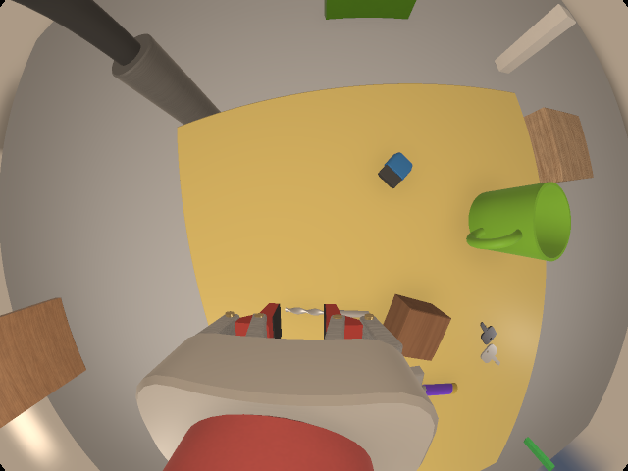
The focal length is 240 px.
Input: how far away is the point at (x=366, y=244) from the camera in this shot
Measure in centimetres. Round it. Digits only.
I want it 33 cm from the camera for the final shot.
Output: 26
